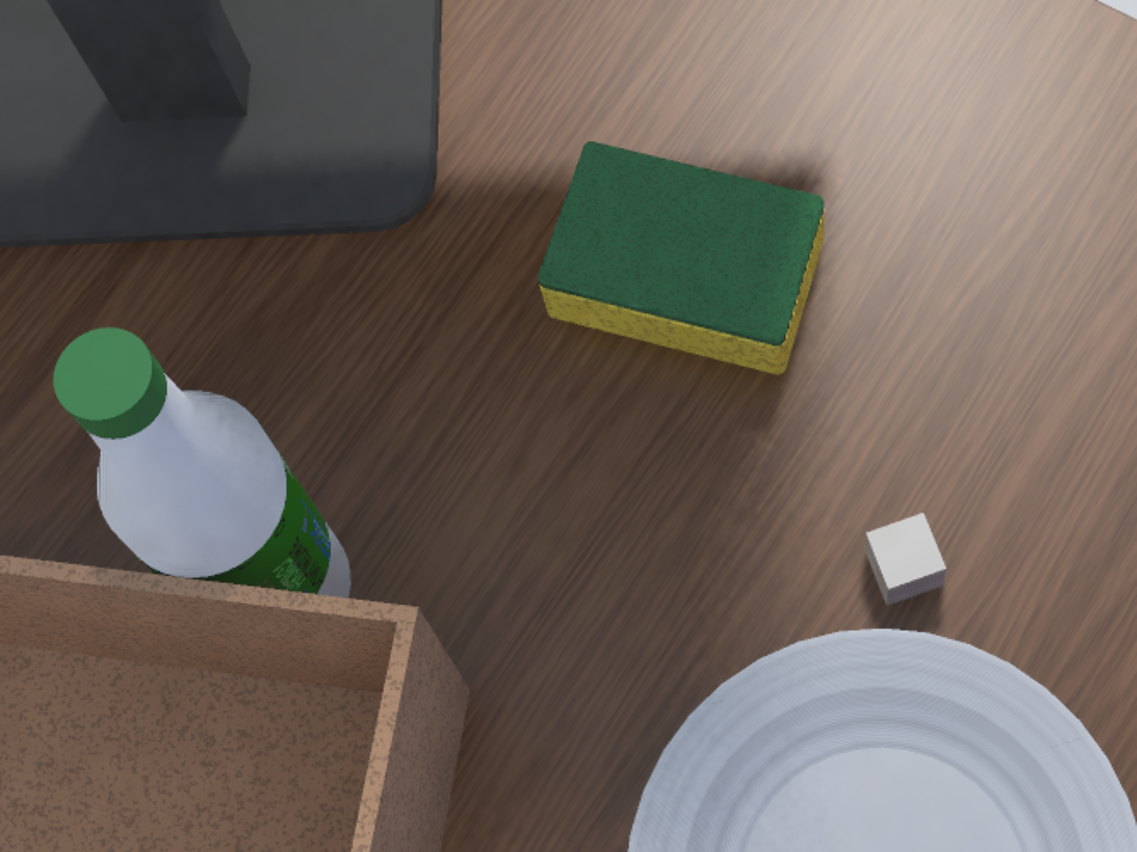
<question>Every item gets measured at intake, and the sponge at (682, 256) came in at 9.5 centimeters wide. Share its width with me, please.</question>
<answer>9.5 centimeters</answer>
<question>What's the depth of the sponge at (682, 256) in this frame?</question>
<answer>about 113 centimeters</answer>
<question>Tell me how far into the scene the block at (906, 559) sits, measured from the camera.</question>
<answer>about 107.5 centimeters</answer>
